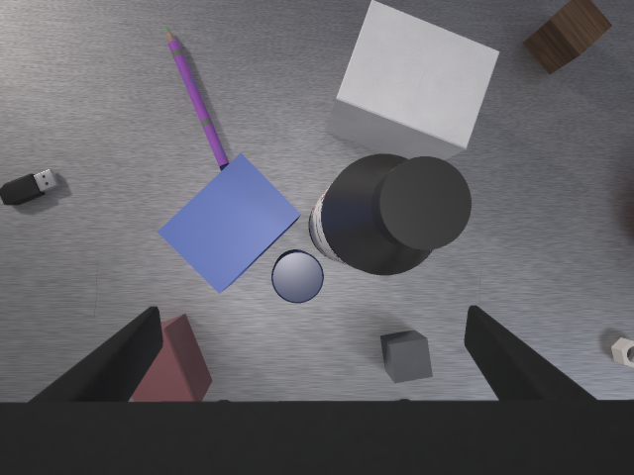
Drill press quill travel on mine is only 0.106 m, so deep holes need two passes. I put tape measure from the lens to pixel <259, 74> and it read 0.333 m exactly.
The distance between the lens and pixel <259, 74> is 0.333 m.
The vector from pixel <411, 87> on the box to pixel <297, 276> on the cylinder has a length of 0.146 m.
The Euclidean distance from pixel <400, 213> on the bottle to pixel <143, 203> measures 0.249 m.
